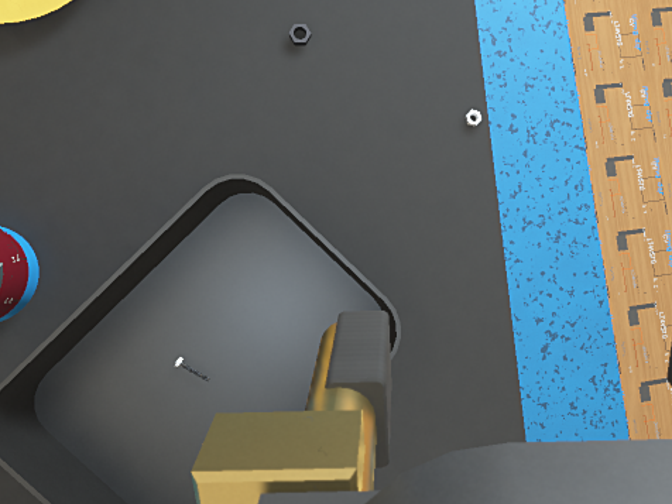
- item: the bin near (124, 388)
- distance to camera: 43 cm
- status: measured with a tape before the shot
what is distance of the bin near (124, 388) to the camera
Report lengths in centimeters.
Using the given value, 43 cm.
